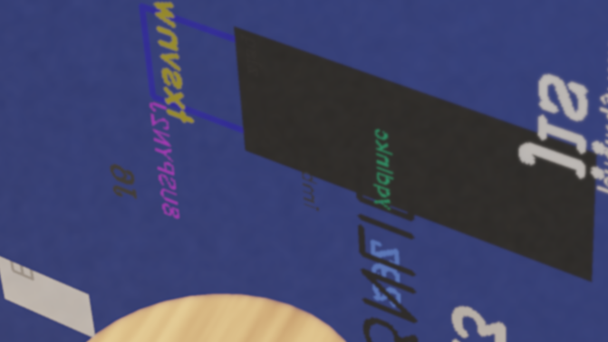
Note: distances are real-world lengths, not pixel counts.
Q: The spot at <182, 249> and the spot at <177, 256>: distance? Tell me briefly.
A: ~3mm
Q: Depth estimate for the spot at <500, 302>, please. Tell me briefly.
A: Around 380mm.
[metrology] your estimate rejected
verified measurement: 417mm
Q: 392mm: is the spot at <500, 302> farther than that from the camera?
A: yes
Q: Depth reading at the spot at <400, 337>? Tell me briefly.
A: The depth is 441mm.
